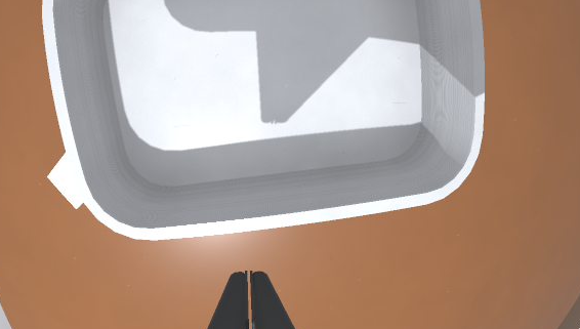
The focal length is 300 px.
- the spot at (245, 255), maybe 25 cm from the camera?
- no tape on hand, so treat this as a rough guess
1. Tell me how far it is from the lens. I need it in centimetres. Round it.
20 cm.
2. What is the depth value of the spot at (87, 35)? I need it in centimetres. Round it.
12 cm.
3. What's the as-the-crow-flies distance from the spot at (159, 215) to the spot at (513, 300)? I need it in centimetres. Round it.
40 cm.
